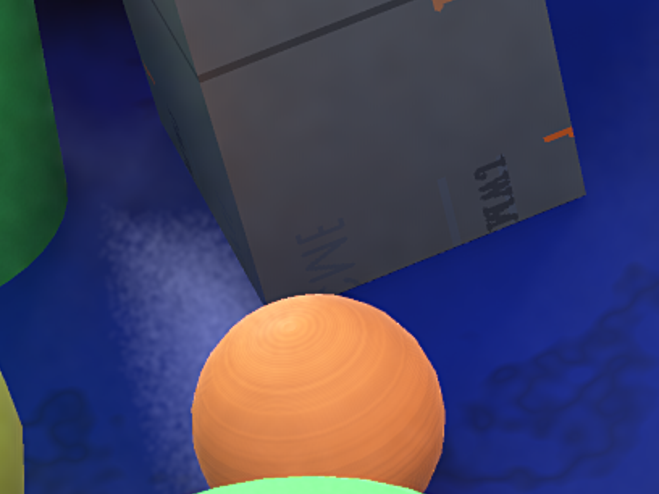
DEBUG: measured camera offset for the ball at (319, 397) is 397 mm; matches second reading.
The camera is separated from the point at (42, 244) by 481 mm.
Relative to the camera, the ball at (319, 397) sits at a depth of 397 mm.
